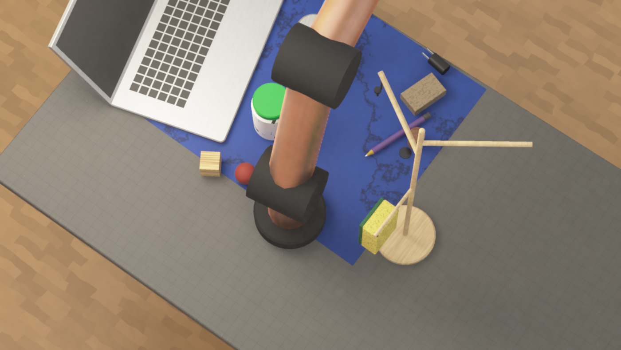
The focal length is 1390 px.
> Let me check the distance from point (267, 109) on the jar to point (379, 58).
The distance is about 0.28 meters.
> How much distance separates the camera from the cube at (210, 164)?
Somewhere near 2.54 meters.
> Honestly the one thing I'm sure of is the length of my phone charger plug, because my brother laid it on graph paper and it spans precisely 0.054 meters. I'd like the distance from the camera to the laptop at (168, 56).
Estimated at 2.64 meters.
